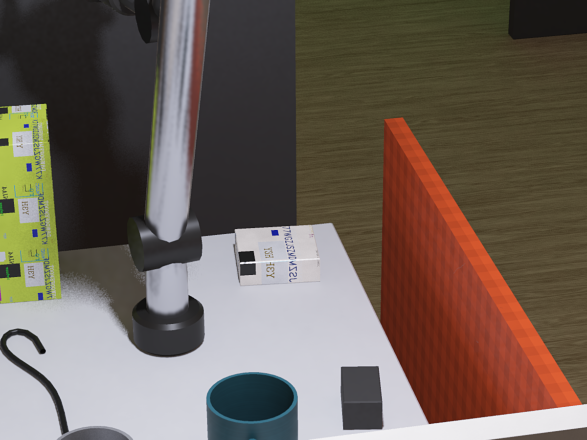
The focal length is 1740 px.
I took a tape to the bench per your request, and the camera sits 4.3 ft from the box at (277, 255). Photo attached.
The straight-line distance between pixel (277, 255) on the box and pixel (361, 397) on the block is 0.7 ft.
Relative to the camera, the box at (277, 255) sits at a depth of 4.3 ft.
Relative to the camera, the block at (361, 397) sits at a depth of 3.7 ft.
